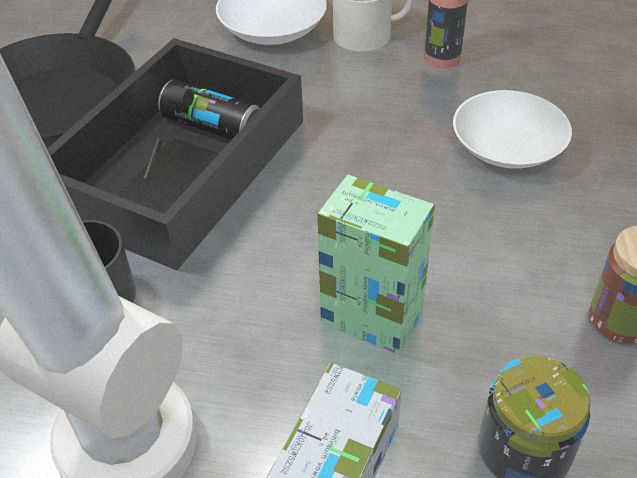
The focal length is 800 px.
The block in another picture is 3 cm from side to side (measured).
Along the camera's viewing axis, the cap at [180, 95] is 102 cm out.
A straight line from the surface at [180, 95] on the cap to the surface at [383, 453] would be 53 cm long.
